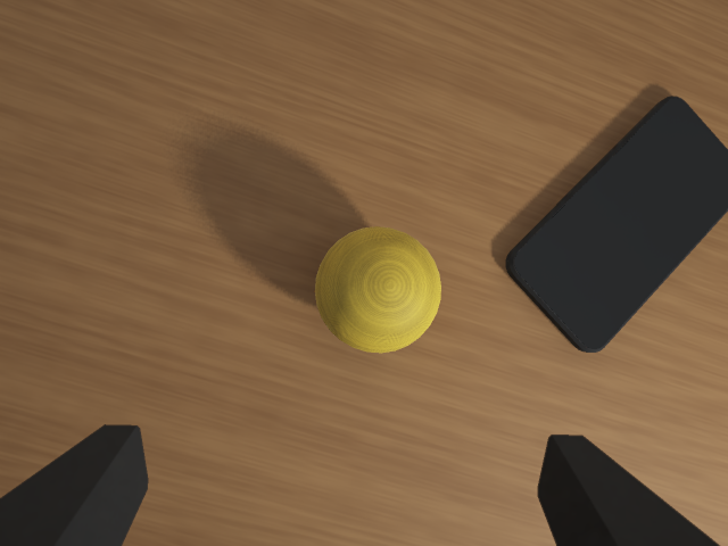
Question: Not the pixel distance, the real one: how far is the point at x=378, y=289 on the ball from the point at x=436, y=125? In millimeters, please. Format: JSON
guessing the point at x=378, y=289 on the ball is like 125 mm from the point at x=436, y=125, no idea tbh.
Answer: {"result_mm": 115}

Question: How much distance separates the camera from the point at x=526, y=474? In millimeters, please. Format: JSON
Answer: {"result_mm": 259}

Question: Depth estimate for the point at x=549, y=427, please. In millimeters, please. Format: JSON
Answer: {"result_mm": 263}

